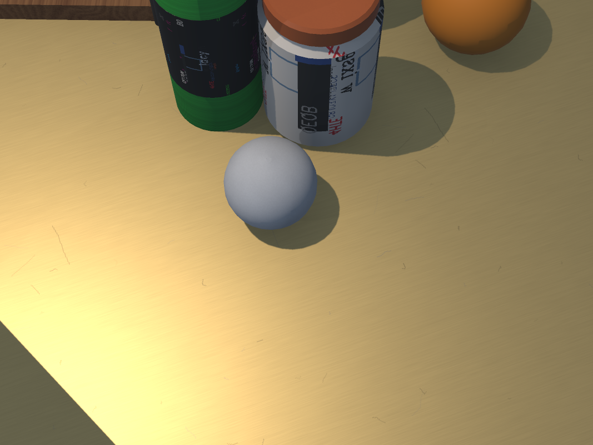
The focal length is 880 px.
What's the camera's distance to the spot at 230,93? Looks like 54.8 centimetres.
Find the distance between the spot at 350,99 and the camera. The camera is 53.2 centimetres from the spot at 350,99.
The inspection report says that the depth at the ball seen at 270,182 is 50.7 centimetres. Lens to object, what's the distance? That's 50.7 centimetres.
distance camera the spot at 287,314 52.9 centimetres.
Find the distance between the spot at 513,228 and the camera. That's 55.3 centimetres.
